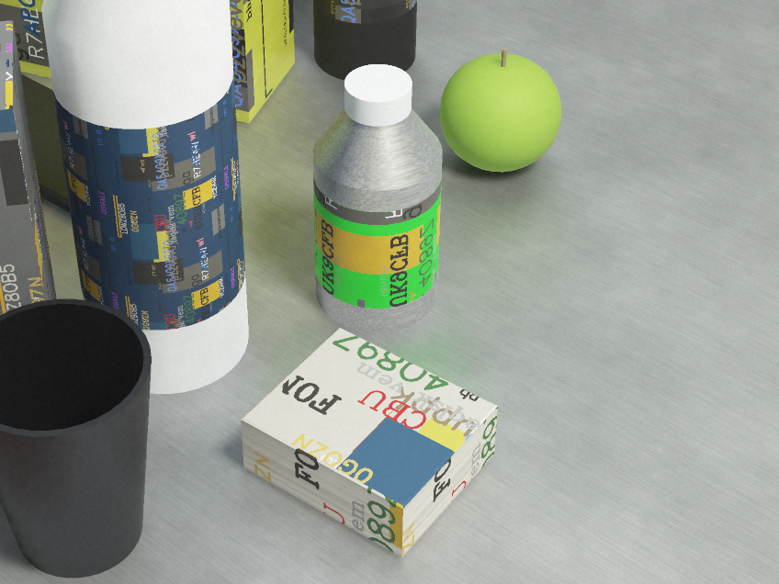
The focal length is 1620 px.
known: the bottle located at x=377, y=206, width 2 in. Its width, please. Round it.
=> 2 in.
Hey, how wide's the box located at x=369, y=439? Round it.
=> 3 in.
